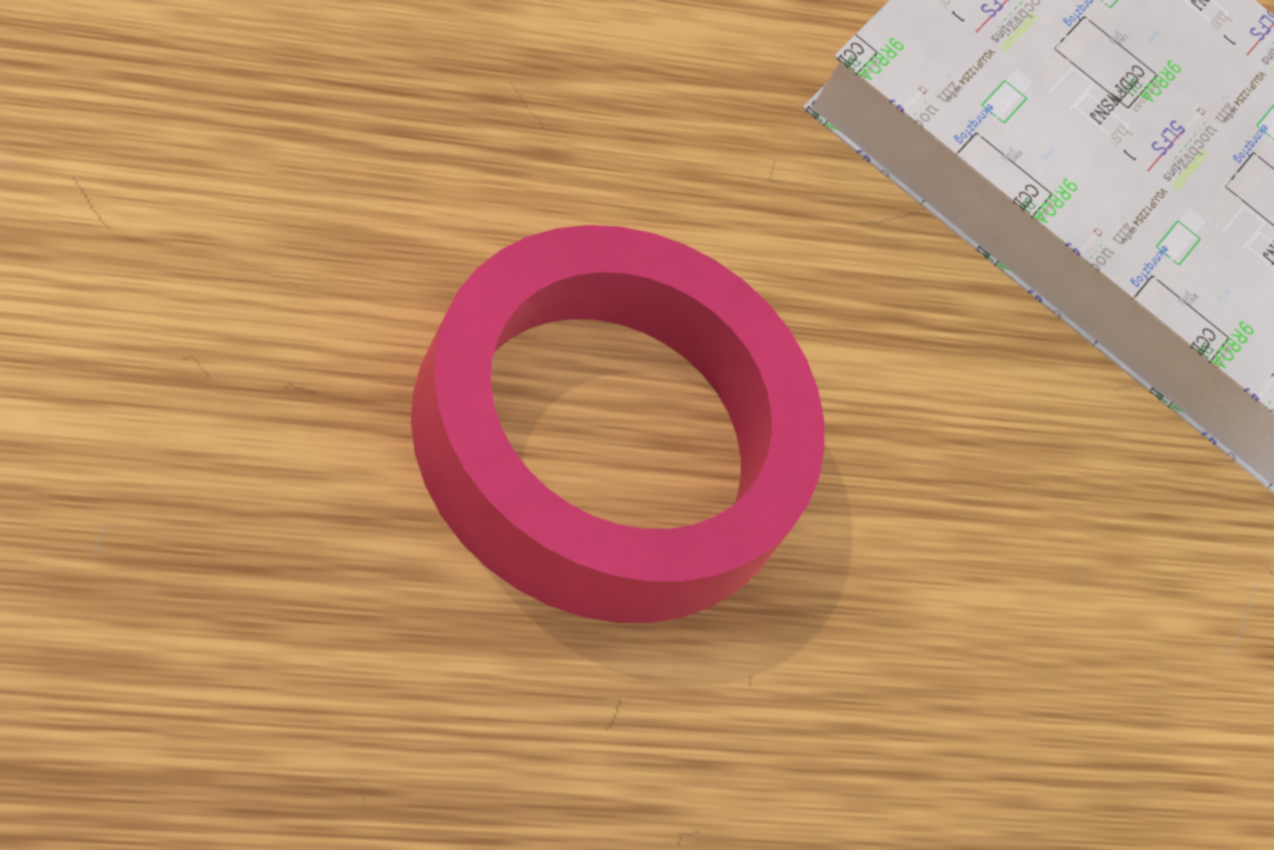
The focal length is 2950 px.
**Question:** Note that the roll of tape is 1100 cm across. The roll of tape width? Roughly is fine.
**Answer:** Roughly 10 cm. The 1100 cm figure must have the wrong number or unit.

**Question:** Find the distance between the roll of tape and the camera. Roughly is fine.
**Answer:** roughly 73 cm

